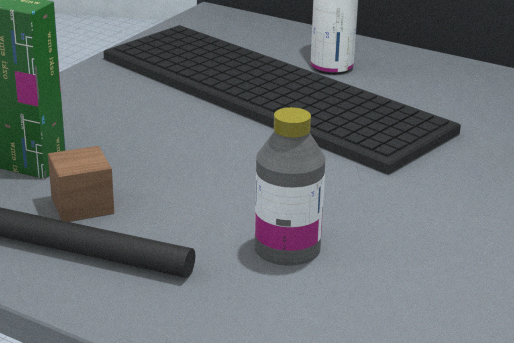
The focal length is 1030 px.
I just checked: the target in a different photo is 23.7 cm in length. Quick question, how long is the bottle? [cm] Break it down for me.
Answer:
Depth ~ 85.6 cm
Opposite edges: (287, 265), (292, 108)
Size in pixels = sqrt((292 - 287)**2 + (265 - 108)**2) = 157 px
Real size = depth * size in pixels / focal length = 85.6 * 157 / 1030 = 13.0 cm
